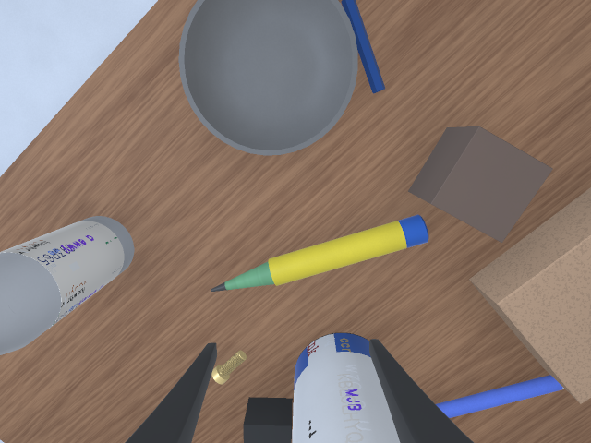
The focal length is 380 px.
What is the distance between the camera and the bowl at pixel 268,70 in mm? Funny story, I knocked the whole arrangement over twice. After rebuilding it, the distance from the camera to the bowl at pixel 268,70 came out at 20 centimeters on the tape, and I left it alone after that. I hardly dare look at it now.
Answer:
200
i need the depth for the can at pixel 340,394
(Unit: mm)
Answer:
179
